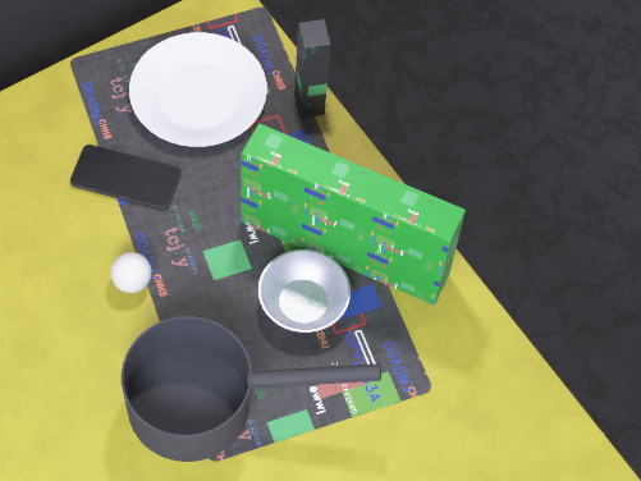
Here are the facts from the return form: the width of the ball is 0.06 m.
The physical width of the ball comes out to 0.06 m.
